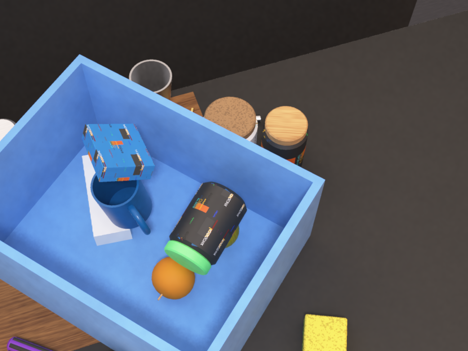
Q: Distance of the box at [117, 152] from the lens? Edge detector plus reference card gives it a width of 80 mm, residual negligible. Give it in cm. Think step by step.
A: True size ≈ 8.0 cm (as stated)
Endpoints: (87, 153), (147, 150)
Apparent size = √((147 - 87)² + (153 - 150)²) = 60 px
Focal length ≈ 690 px
Depth = focal length × true size / apparent size = 690 × 8.0 / 60 = 92.0 cm
